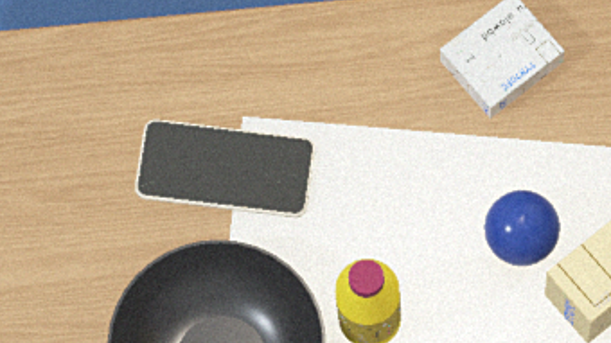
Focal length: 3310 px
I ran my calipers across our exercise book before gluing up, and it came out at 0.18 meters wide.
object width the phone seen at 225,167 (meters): 0.07
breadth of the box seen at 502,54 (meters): 0.09
